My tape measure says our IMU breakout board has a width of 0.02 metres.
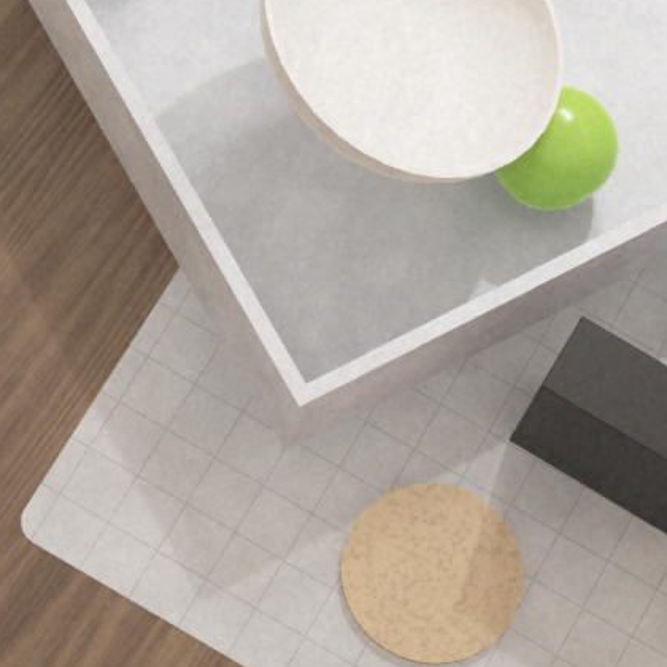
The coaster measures 0.09 metres across.
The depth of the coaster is 1.27 metres.
